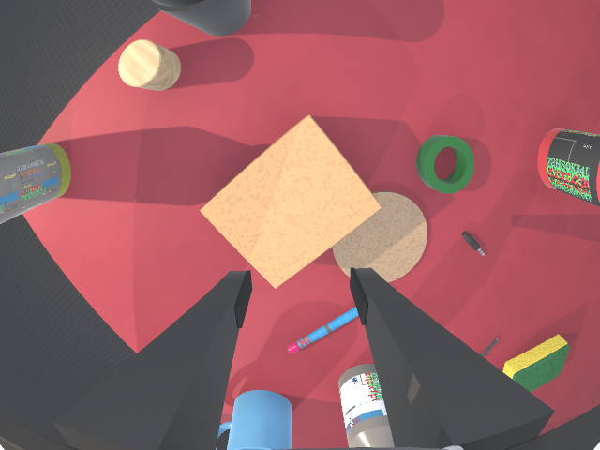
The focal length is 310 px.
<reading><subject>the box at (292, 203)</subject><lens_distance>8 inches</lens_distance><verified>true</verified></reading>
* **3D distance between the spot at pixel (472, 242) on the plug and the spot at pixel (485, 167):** 3 inches
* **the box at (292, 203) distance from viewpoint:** 8 inches
